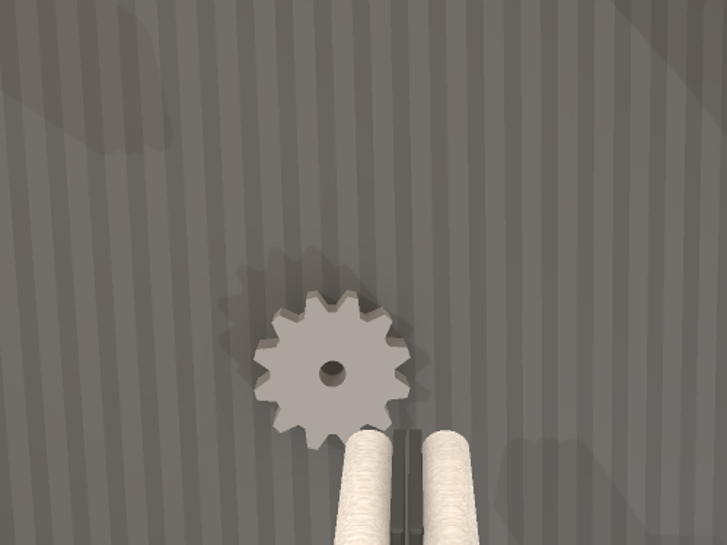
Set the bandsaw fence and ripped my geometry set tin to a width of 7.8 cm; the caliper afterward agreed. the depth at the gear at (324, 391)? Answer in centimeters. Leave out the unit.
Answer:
21.4
